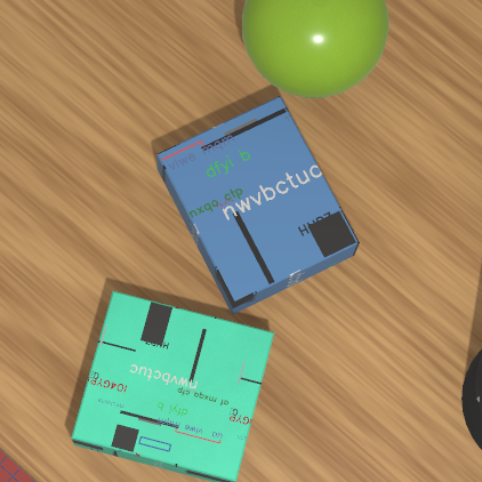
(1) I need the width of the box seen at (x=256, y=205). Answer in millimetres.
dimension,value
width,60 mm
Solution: 60
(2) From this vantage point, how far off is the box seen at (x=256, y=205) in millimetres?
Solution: 685
